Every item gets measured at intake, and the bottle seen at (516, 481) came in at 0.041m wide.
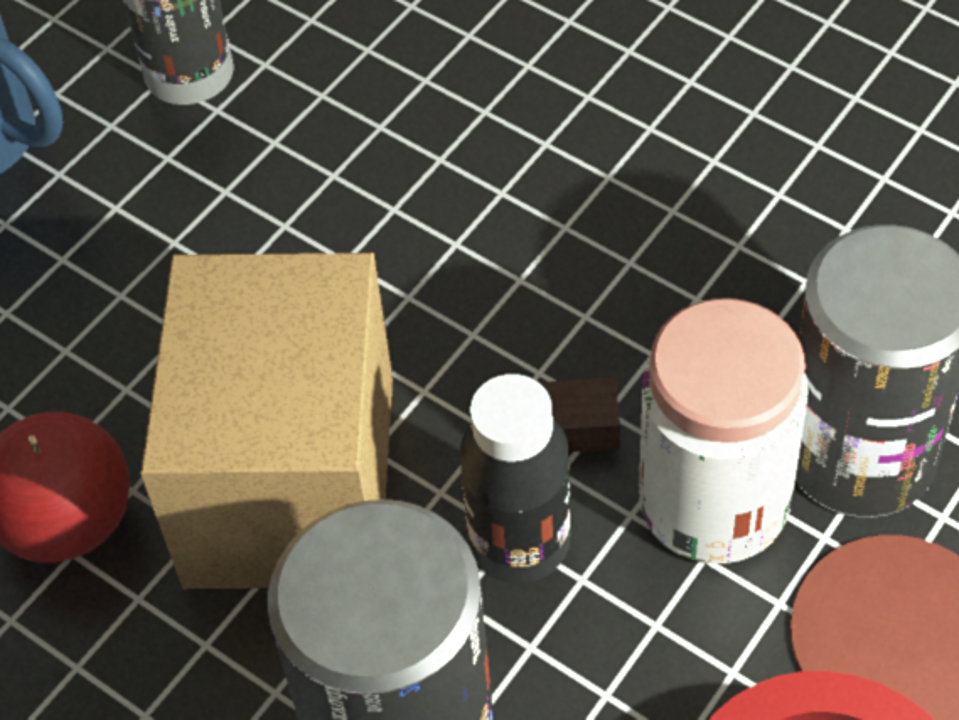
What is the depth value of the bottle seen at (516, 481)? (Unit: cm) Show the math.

Real span = 4.1 cm (from the question)
Edges: (462, 478), (568, 478)
Apparent span = 568 − 462 = 106 px
Focal length ≈ 1990 px
Distance = focal length × real span / apparent span = 1990 × 4.1 / 106 = 77.0 cm
